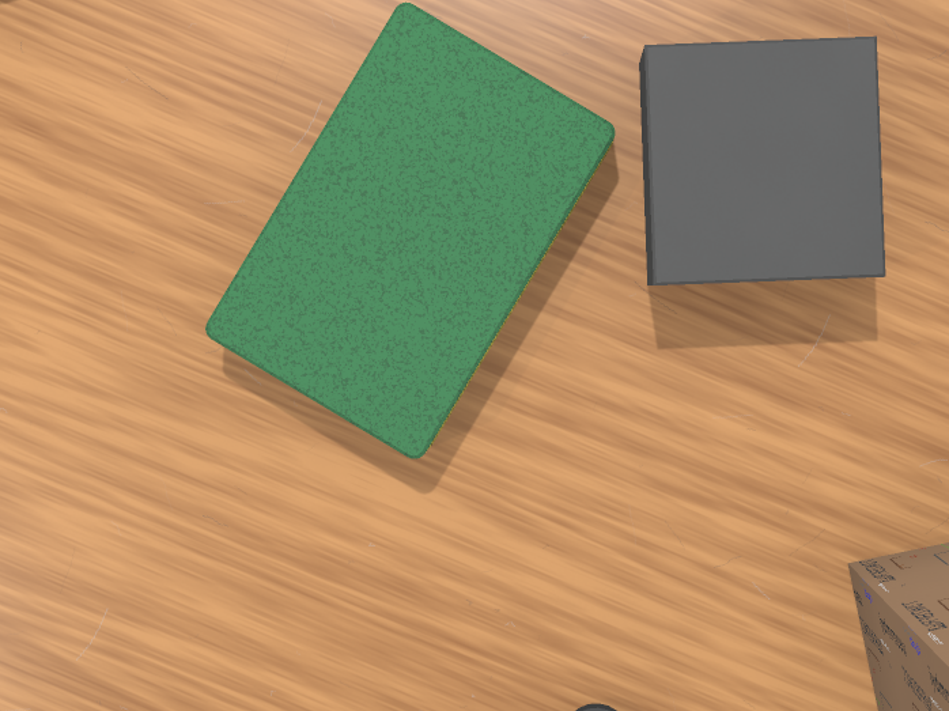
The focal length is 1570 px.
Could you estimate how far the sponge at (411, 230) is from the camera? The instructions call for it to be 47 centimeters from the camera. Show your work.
Real size ≈ 10.7 cm
Endpoints: (311, 397), (511, 64)
Size in pixels = sqrt((511 - 311)^2 + (397 - 64)^2) = 388 px
Depth = focal length * real size / size in pixels = 1570 * 10.7 / 388 = 43.3 cm
